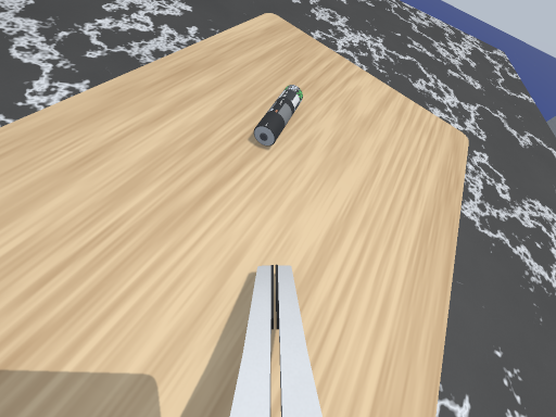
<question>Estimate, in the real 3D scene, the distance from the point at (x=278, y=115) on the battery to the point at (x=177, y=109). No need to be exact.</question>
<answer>6 centimetres</answer>
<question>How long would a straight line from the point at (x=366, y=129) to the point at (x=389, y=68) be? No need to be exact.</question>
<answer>12 centimetres</answer>
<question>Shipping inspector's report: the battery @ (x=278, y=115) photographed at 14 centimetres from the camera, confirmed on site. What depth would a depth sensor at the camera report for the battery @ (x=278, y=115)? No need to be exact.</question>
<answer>14 centimetres</answer>
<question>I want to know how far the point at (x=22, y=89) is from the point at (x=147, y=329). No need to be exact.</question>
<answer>14 centimetres</answer>
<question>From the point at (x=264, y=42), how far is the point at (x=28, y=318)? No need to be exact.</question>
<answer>23 centimetres</answer>
